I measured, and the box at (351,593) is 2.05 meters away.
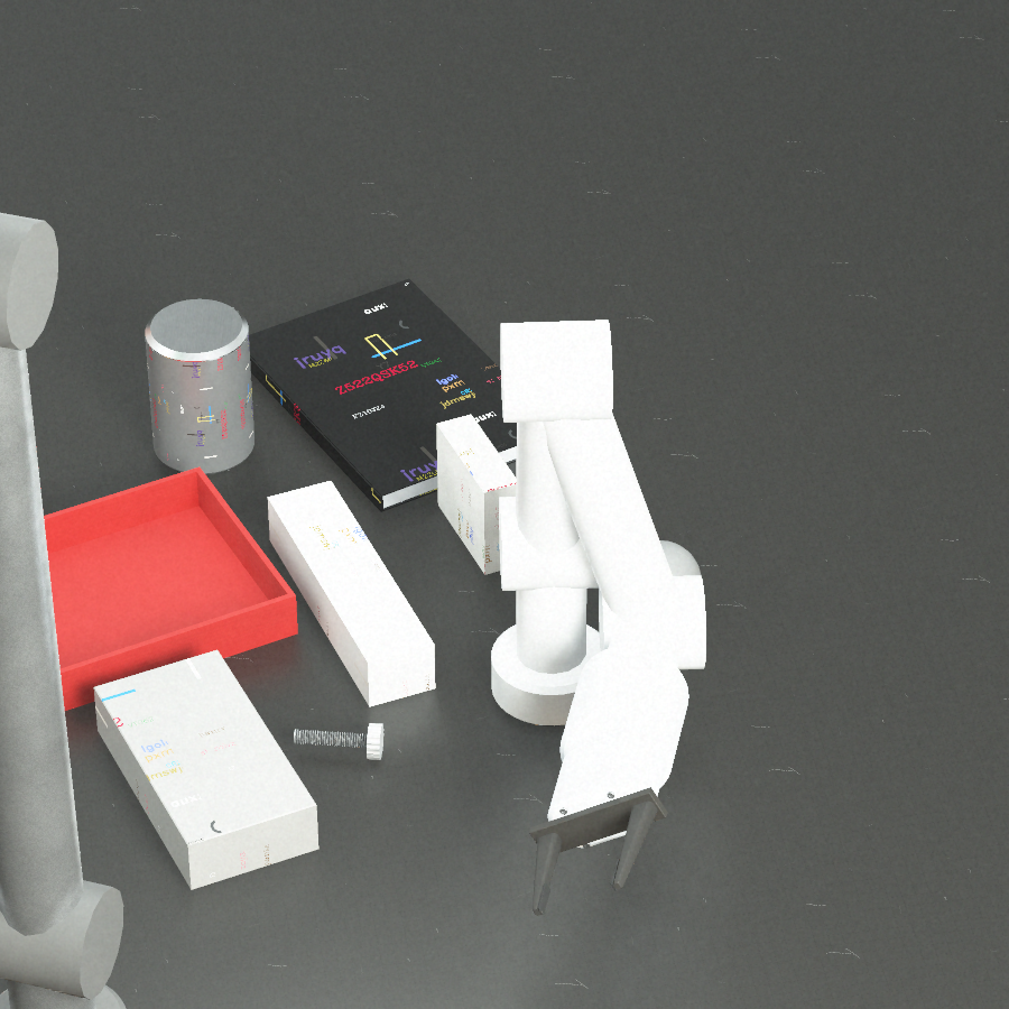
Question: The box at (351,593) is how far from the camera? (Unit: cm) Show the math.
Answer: Distance from the camera = 205.0 cm (from the question)
No estimate is needed, so the answer is 205.0 cm.
